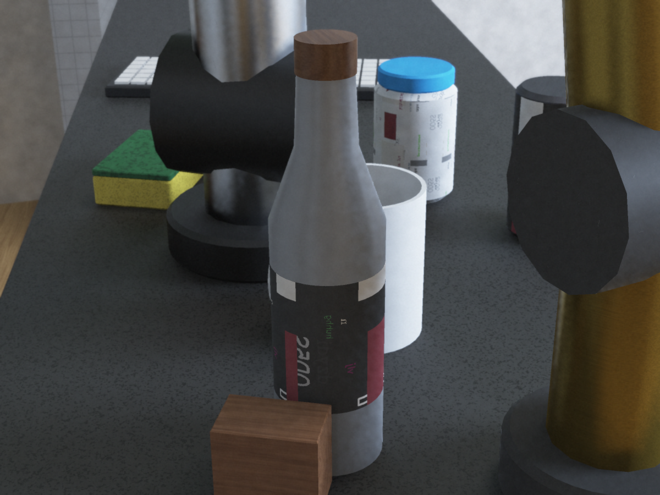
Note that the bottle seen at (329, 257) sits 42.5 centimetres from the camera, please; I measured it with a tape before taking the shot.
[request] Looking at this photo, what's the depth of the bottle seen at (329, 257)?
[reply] 42.5 centimetres
